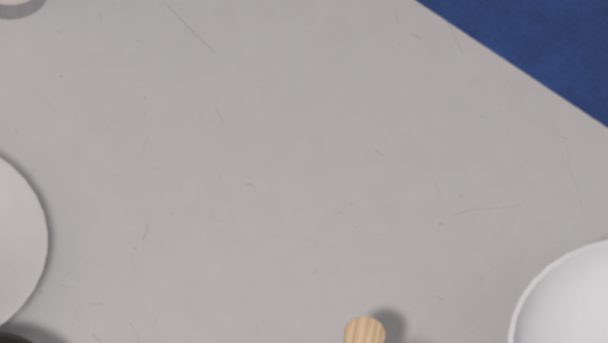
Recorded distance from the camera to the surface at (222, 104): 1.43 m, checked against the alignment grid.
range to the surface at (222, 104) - 1.43 m
